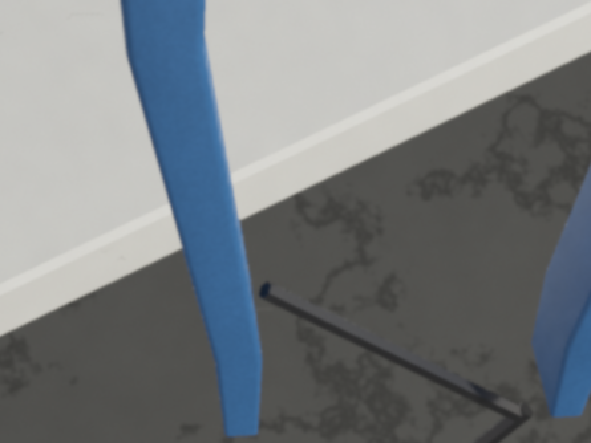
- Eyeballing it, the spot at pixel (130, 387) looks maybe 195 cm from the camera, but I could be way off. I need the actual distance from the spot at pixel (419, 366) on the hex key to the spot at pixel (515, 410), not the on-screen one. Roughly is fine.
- Just about 2 cm.
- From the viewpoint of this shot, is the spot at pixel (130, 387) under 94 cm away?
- no
